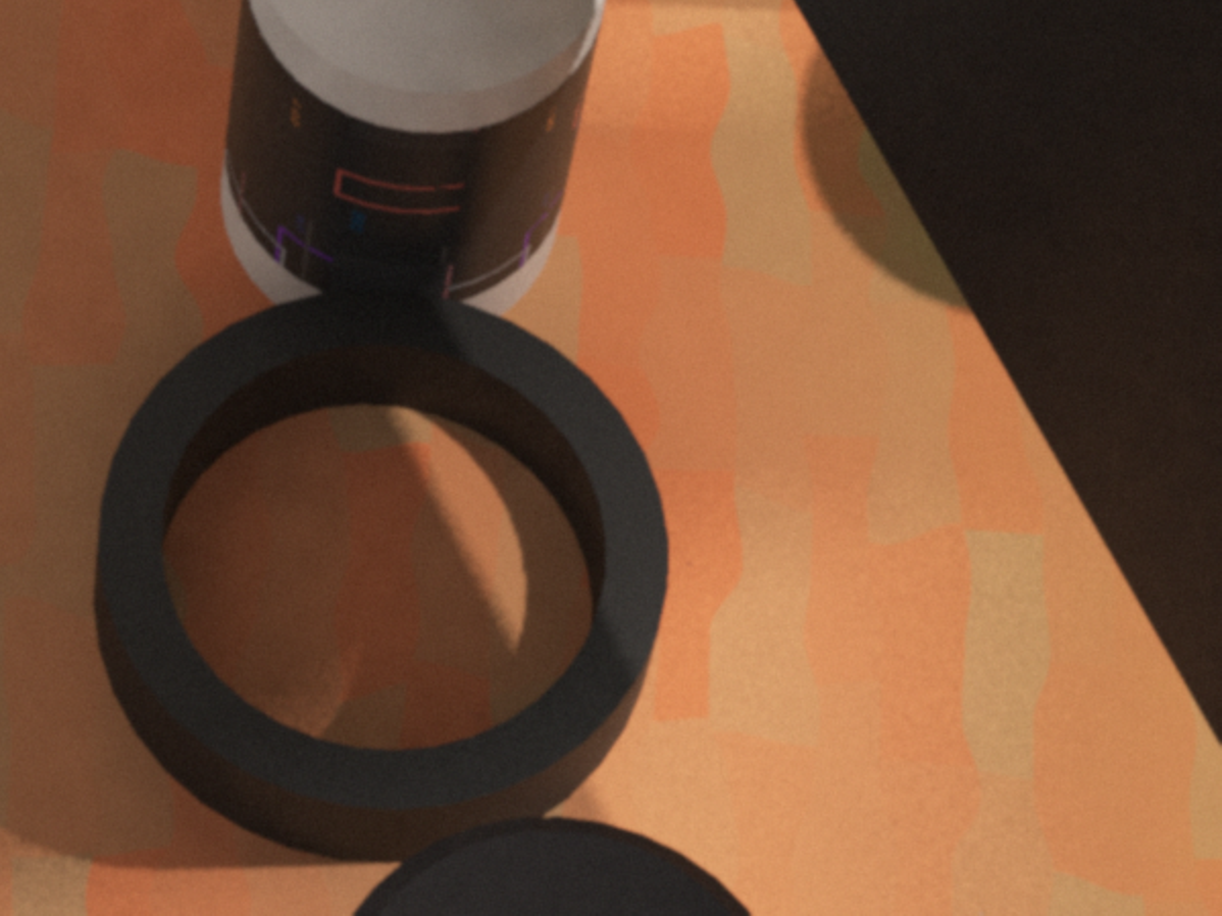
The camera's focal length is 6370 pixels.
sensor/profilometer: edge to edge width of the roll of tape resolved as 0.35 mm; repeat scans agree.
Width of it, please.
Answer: I think there's been a mix-up: it looks like 96 mm, not 0.35 mm.
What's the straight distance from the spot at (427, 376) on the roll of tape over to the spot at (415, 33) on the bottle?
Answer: 91 mm
